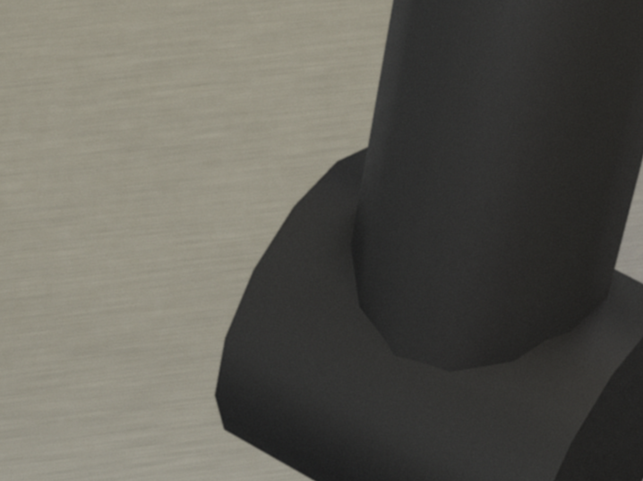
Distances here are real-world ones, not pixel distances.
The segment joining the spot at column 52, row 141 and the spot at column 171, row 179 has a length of 9.5 cm.
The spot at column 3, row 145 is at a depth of 208.2 cm.
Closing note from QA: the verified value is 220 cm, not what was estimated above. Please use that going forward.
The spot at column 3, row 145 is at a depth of 220 cm.
